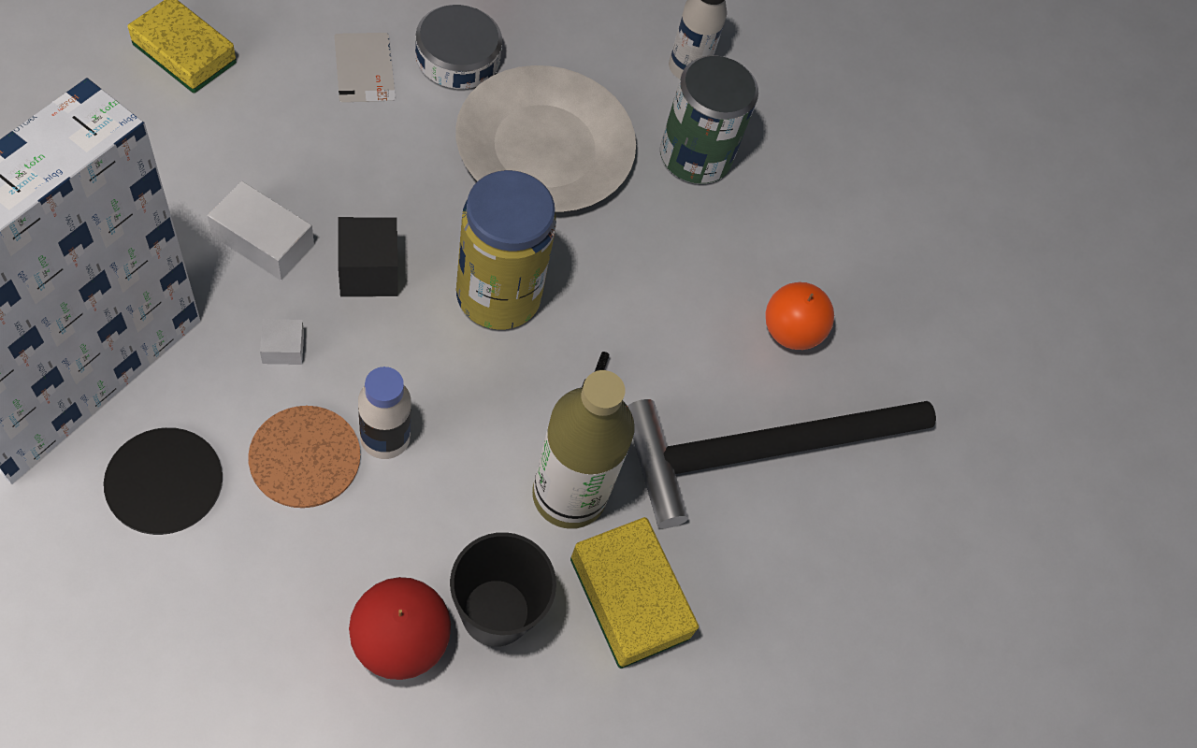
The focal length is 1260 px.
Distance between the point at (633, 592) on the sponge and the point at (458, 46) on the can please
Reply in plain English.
Roughly 22.4 inches in a straight line.
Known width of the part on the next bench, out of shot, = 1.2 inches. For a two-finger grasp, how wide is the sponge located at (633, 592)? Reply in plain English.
I'd put it at 2.8 inches.
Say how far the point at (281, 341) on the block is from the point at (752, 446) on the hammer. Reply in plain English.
I get 16.3 inches.
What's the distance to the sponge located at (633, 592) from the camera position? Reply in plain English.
39.4 inches from the camera.
